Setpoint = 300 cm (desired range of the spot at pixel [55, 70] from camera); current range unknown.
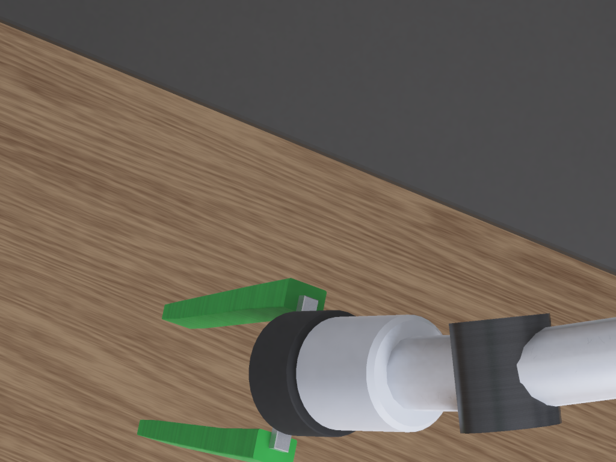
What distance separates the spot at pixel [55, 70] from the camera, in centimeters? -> 241.8
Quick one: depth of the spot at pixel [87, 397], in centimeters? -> 240.1
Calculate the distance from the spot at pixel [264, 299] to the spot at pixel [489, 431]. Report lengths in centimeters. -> 22
